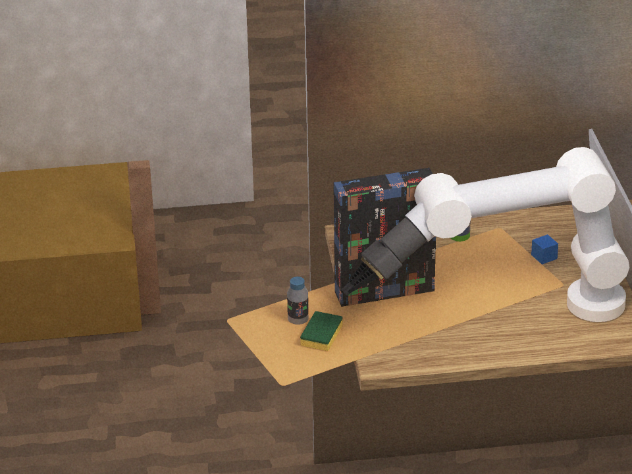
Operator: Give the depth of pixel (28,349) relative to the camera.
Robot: Pixel (28,349) sits about 541cm away.
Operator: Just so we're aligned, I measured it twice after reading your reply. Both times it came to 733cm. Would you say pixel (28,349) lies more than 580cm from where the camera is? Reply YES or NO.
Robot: YES
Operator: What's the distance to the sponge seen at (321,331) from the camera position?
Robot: Depth: 535cm.
